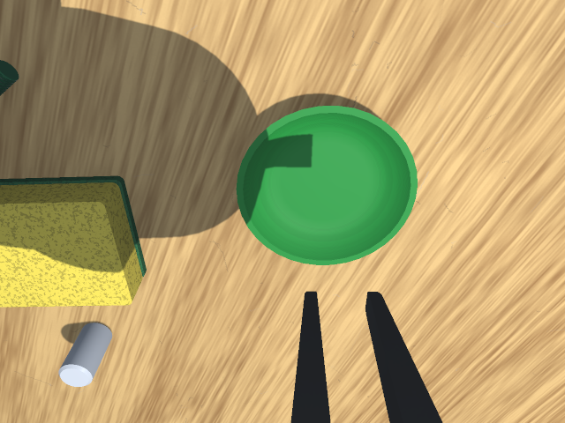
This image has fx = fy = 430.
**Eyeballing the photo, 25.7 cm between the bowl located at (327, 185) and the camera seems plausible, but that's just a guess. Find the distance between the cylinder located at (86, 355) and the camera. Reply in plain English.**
Somewhere near 23.8 cm.

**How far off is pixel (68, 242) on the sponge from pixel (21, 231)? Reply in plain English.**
Estimated: 2 cm.

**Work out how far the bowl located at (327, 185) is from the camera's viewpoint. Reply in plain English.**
About 20.5 cm.

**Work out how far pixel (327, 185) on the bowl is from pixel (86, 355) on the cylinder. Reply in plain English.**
Estimated: 16.2 cm.

